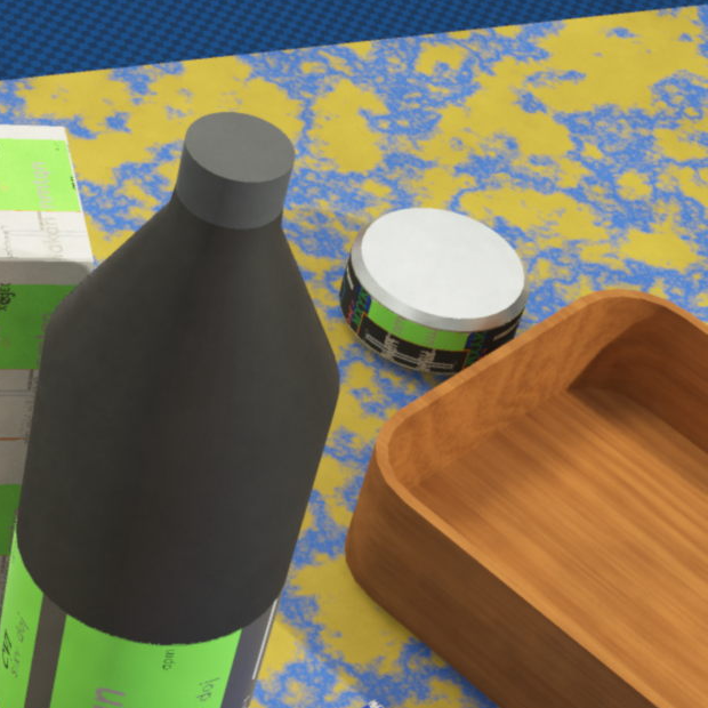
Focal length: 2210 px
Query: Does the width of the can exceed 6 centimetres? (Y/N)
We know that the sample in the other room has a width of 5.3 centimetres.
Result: Y
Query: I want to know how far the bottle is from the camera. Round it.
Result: about 63 centimetres
